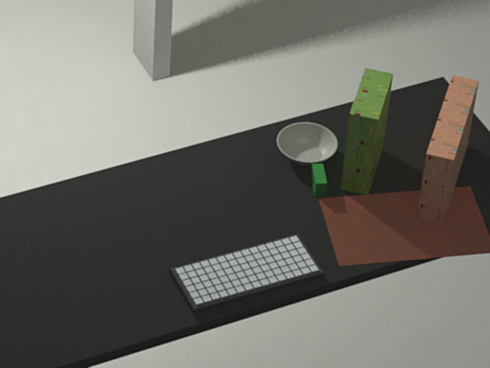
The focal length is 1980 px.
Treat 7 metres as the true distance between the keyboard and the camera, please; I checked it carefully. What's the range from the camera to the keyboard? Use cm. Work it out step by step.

Distance ~ 700.0 cm (given)
Answer: 700.0 cm
